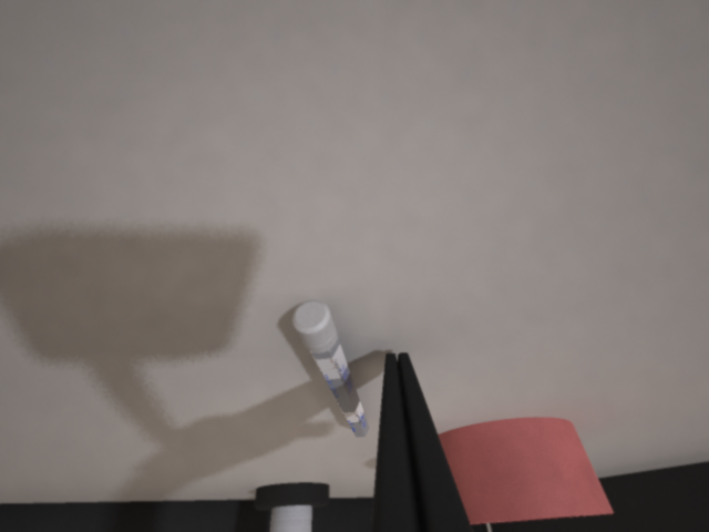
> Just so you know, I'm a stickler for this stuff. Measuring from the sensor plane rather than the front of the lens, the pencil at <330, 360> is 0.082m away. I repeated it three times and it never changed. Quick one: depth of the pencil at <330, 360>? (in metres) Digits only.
0.082
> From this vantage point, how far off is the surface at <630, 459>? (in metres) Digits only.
0.318
